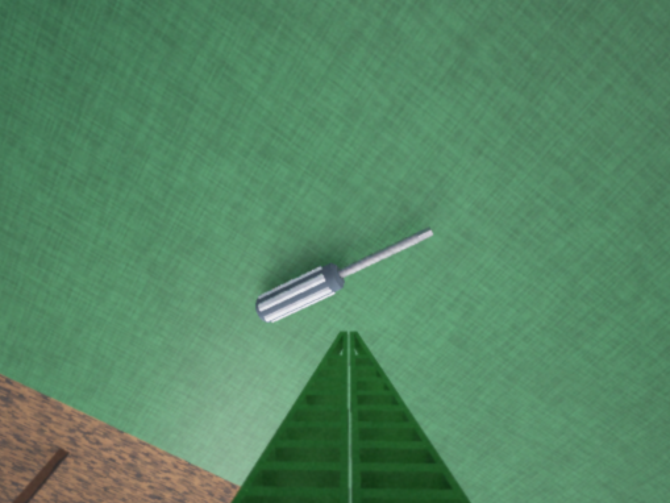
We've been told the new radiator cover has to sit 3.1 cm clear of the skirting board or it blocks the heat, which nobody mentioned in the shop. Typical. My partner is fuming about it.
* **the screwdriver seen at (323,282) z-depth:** 24.5 cm
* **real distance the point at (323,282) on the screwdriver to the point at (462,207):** 11.5 cm
